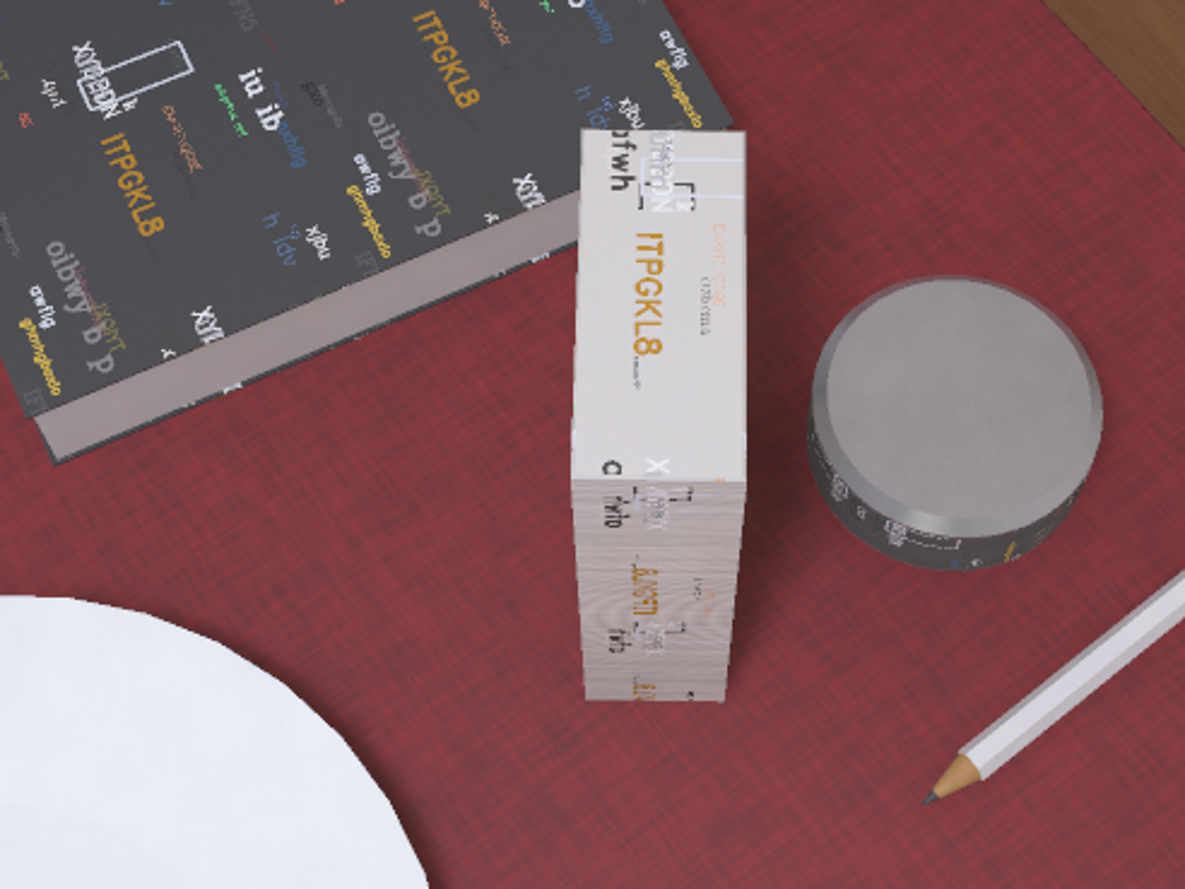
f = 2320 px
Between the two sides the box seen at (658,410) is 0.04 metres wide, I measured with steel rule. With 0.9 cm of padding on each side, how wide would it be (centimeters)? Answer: 5.8 cm
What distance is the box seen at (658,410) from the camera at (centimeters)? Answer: around 54.2 cm
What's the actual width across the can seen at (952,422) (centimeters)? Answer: around 8.5 cm
